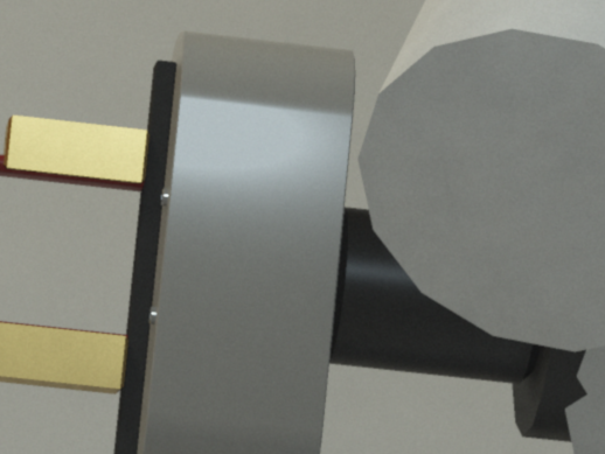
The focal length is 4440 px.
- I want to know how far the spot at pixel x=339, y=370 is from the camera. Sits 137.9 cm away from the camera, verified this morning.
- 137.9 cm.
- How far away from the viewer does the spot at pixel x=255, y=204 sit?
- 118.4 cm from the camera.
